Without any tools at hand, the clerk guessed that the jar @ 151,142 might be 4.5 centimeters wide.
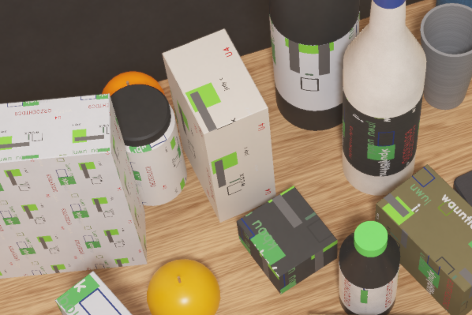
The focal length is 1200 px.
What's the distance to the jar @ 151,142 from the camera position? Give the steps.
Physical span: about 5.5 cm
Endpoints: (126, 150), (178, 134)
Span in the image = sqrt((178 - 126)^2 + (150 - 134)^2) = 54 px
Distance = focal length * physical span / span in the image = 1200 * 5.5 / 54 = 122.2 cm
